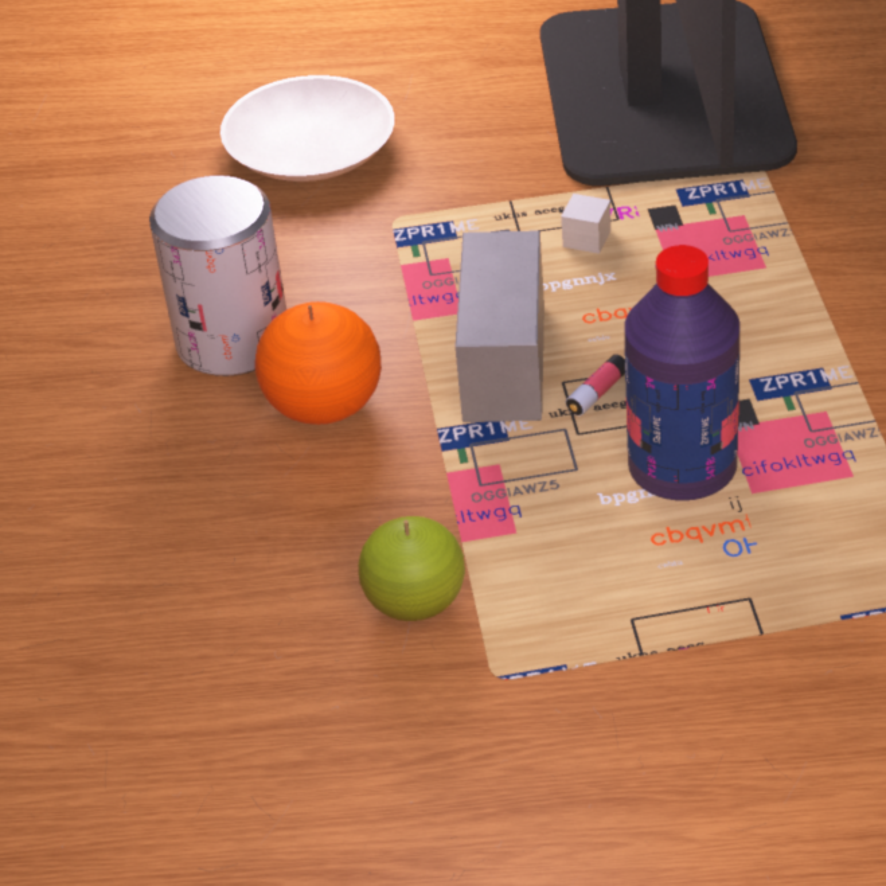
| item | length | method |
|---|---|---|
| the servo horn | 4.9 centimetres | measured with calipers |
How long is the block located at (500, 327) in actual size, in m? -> I'd say 0.13 metres.
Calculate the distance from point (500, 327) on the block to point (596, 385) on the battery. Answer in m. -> I'd say 0.08 metres.
